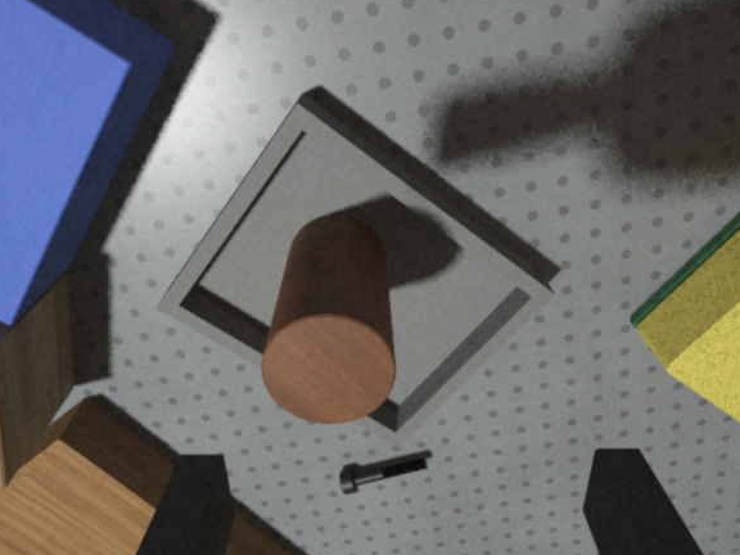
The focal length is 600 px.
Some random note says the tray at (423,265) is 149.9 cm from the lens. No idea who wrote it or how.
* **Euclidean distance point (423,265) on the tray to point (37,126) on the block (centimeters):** 13.8
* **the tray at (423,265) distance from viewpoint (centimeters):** 23.7
